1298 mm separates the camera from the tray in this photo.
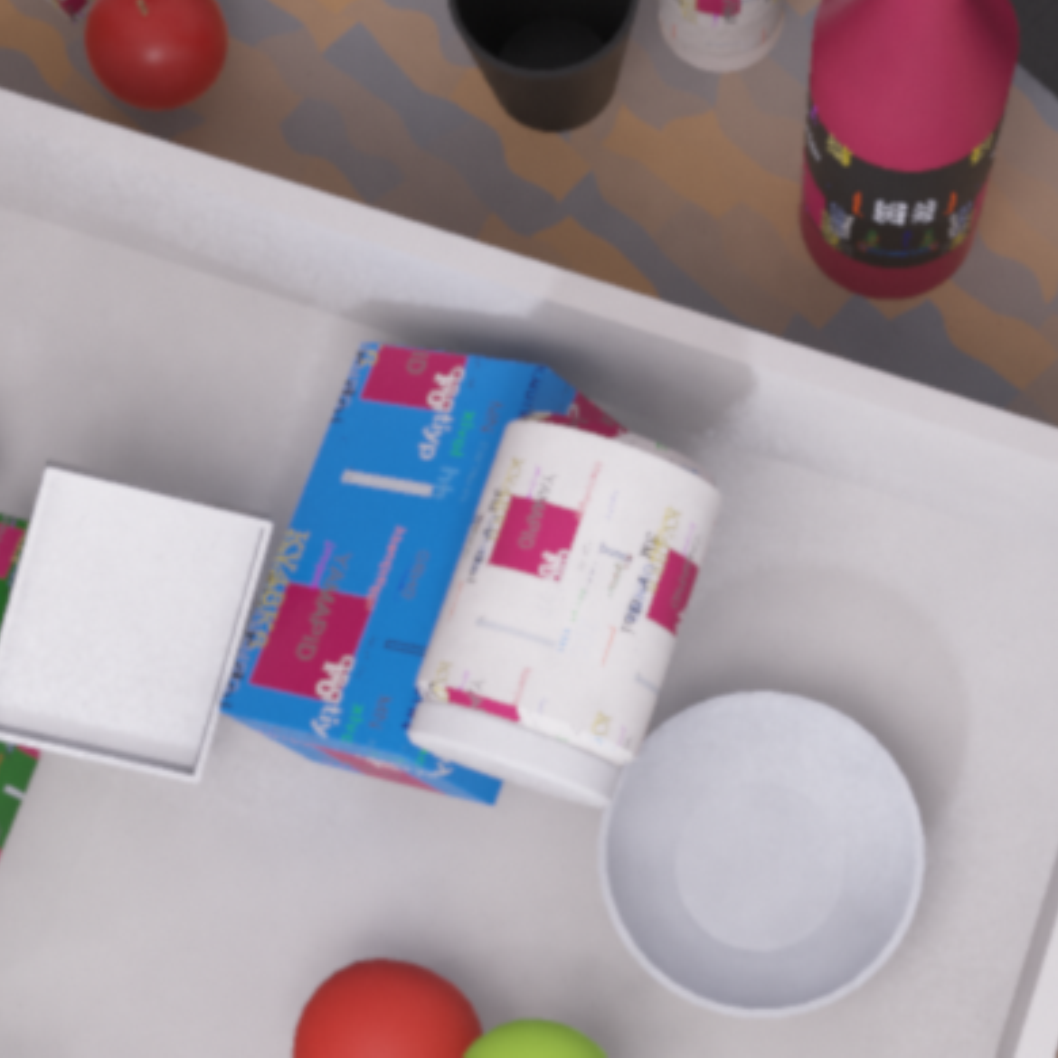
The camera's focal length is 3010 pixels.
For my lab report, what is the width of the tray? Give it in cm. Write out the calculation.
Depth ≈ 129.8 cm, as given
Endpoints: (10, 592), (233, 653)
Apparent span = √((233 − 10)² + (653 − 592)²) = 231 px
Actual span = depth × apparent span ÷ focal length = 129.8 × 231 ÷ 3010 = 10.0 cm
